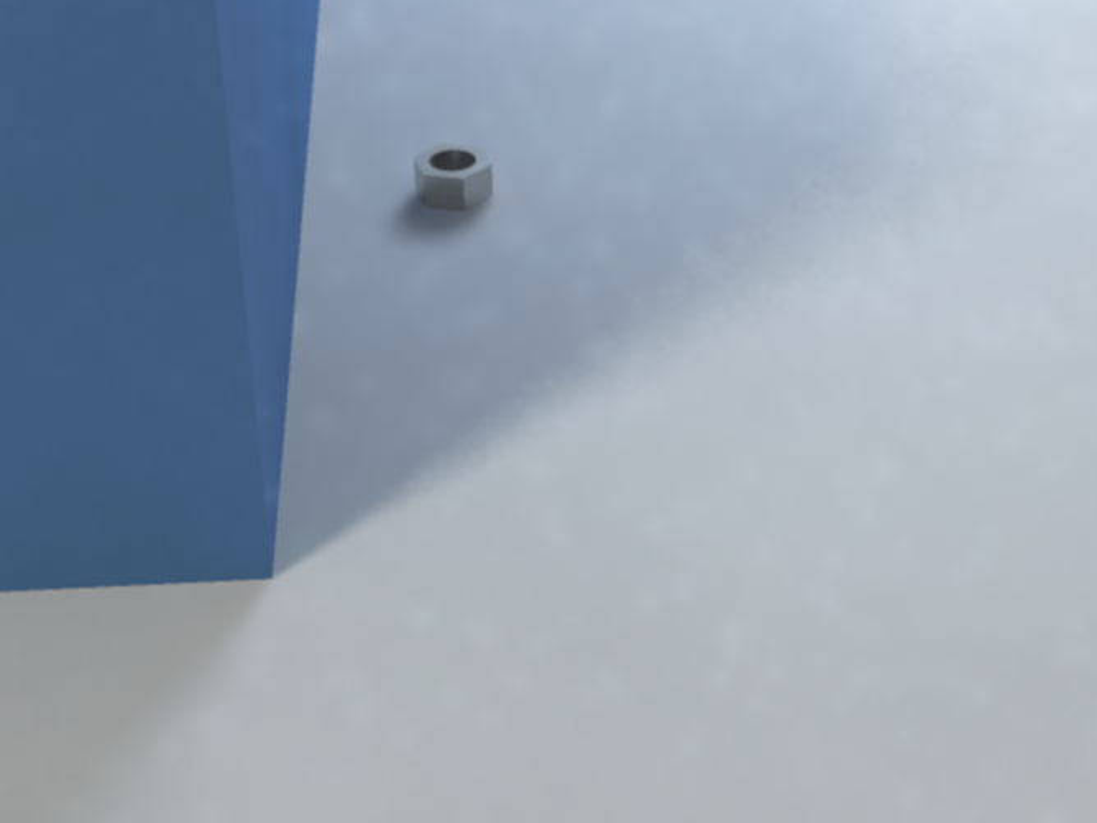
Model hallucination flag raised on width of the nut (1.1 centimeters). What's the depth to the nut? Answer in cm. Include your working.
Actual span ≈ 1.4 cm
Edges: (416, 176), (491, 176)
Span in pixels = 491 − 416 = 75 px
Focal length ≈ 2490 px
Depth = focal length × actual span / span in pixels = 2490 × 1.4 / 75 = 46.5 cm
